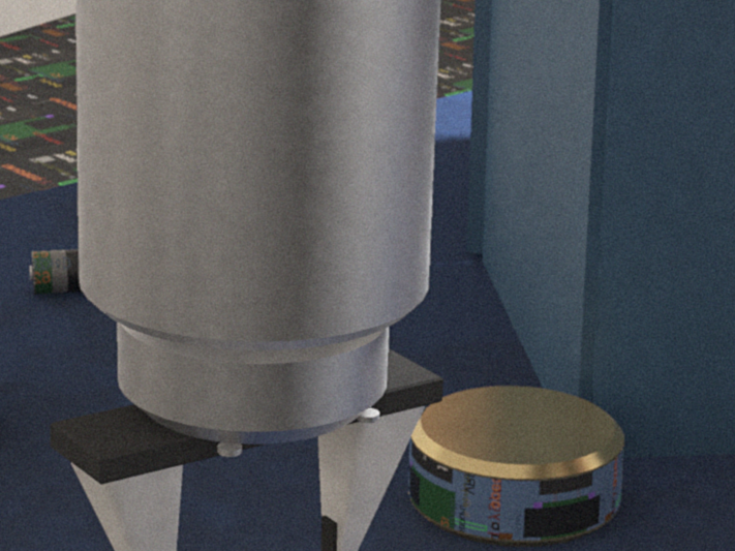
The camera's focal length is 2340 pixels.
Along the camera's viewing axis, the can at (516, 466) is 895 millimetres out.
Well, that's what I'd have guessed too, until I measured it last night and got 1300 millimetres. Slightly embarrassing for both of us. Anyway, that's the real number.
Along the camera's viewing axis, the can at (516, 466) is 1300 millimetres out.
